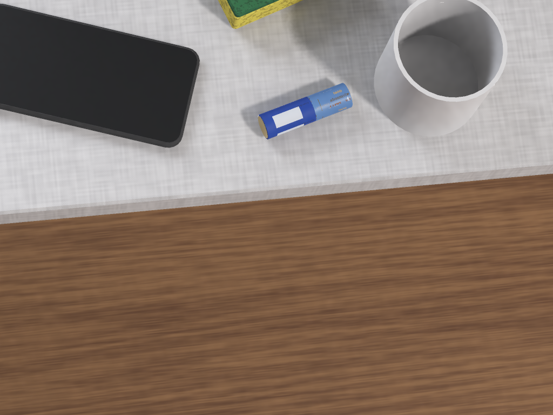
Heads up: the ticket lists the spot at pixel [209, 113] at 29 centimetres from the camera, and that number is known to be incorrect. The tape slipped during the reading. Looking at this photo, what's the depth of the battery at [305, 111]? 121 centimetres
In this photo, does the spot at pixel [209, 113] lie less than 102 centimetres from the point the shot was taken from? no
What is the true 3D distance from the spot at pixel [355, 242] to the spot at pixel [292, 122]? 96 centimetres
